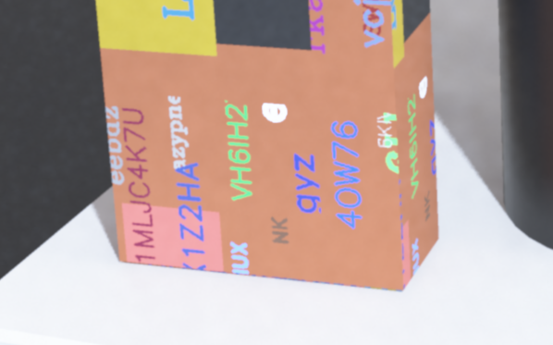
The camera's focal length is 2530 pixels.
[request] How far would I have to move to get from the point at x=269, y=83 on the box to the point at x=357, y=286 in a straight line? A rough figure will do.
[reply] Around 5 centimeters.
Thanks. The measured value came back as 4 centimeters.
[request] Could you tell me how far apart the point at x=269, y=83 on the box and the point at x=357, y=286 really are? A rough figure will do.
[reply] The stated value is 4 centimeters.
